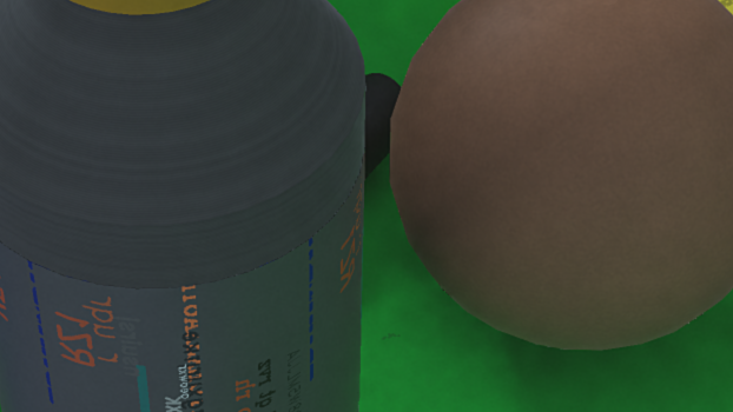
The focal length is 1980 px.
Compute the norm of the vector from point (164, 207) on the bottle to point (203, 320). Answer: Approximately 21 mm.
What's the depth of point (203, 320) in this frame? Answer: Approximately 267 mm.
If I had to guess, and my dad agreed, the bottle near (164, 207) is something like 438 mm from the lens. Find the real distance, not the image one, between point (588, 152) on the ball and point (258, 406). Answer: Approximately 64 mm.
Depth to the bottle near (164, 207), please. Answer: Approximately 253 mm.
